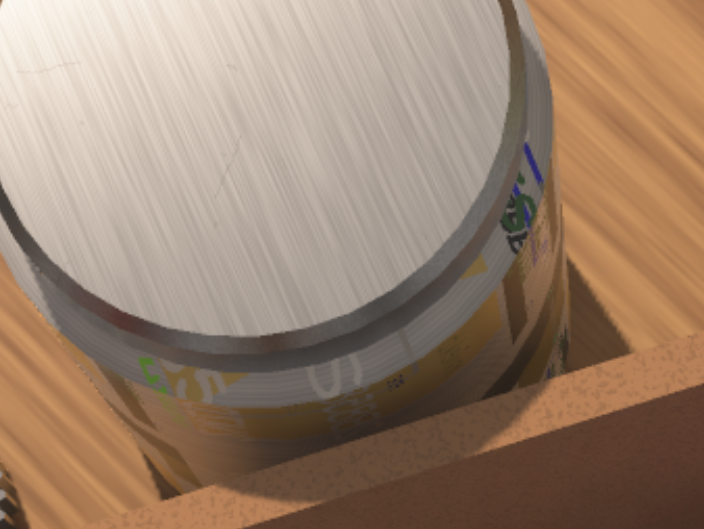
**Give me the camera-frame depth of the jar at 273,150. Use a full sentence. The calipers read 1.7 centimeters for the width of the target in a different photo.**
The camera sees the jar at 273,150 at a depth of 42.9 centimeters.

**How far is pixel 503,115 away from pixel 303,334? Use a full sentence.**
Measured in 3D, the distance from pixel 503,115 to pixel 303,334 is 4 centimeters.

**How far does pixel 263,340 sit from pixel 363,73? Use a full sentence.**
Going straight from pixel 363,73 to pixel 263,340 covers 3.9 centimeters.

